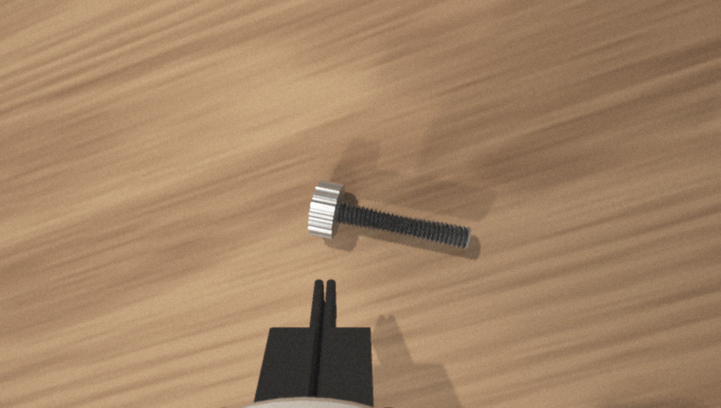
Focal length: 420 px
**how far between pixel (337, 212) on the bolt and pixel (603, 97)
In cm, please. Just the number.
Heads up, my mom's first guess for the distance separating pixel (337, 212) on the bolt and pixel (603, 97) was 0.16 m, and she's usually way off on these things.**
12.1

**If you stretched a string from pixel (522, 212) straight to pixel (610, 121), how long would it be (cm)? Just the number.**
5.1

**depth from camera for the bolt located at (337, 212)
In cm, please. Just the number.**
17.4

